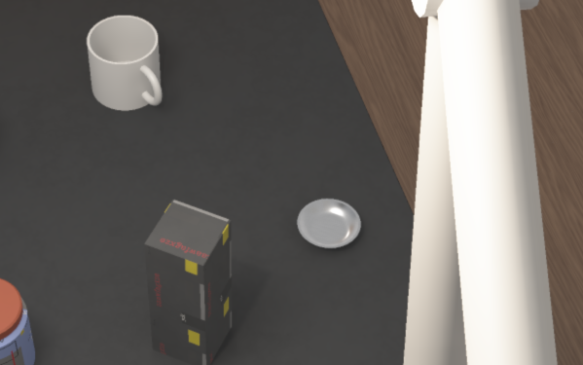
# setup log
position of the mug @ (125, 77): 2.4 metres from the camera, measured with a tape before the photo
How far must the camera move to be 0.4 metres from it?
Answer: 2 metres.
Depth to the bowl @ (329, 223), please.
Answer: About 2.3 metres.
